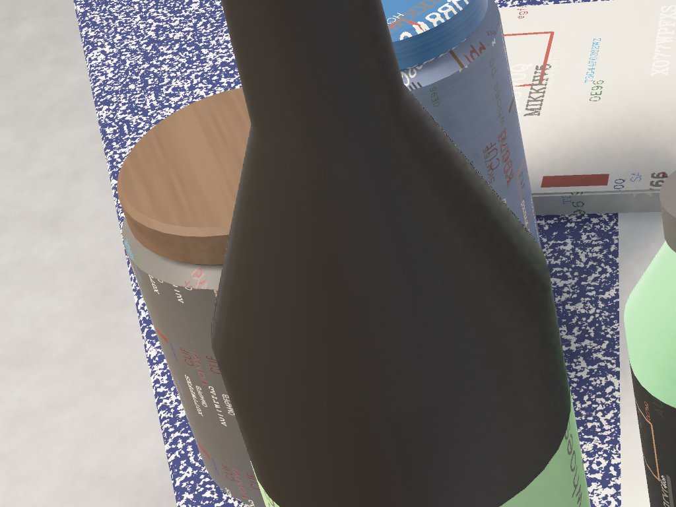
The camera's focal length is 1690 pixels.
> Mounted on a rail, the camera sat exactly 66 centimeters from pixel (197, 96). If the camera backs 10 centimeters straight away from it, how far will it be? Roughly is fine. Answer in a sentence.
That would be 76 centimeters.
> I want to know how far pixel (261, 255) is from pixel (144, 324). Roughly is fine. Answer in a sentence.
Measured point to point, pixel (261, 255) and pixel (144, 324) are 28 centimeters apart.
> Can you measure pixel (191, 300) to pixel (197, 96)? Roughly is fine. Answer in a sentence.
The straight-line distance between pixel (191, 300) and pixel (197, 96) is 25 centimeters.
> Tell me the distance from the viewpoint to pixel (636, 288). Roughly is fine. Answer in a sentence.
The depth of pixel (636, 288) is 39 centimeters.
